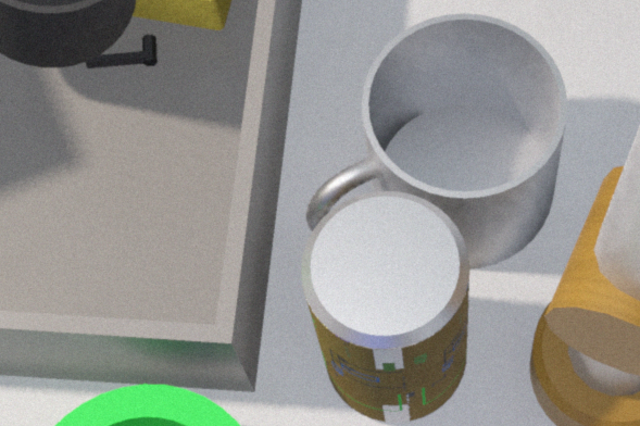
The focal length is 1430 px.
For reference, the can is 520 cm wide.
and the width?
Roughly 6.1 cm. The 520 cm figure must have the wrong number or unit.
